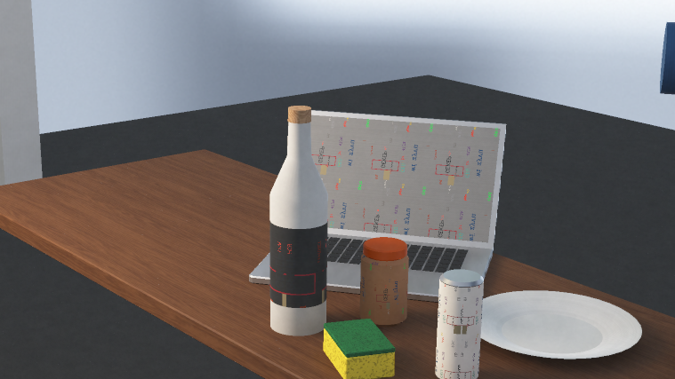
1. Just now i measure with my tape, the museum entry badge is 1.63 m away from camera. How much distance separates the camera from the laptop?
Approximately 1.92 m.
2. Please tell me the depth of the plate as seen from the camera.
Approximately 1.61 m.
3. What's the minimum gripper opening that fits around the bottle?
Approximately 0.07 m.
